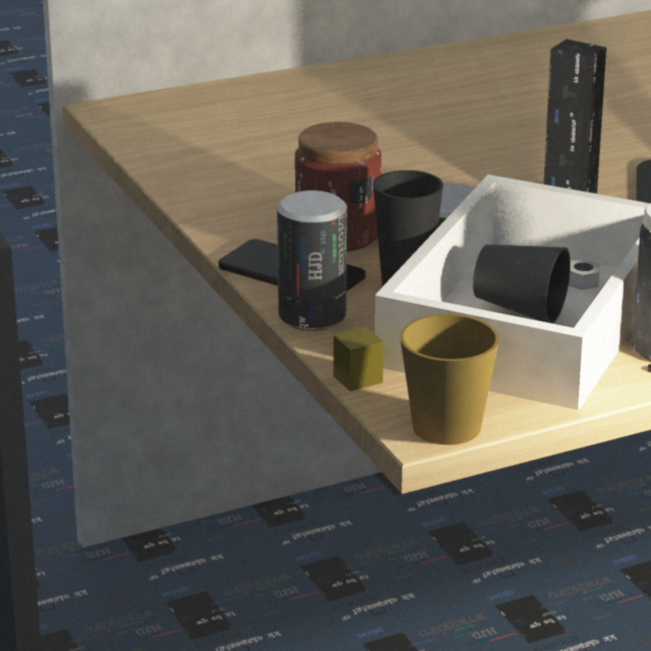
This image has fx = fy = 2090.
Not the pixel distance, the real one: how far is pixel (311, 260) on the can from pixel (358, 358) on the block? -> Around 0.13 m.
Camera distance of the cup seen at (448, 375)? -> Estimated at 1.79 m.
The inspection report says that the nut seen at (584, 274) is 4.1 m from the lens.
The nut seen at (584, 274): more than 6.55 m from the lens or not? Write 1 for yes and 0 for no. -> 0
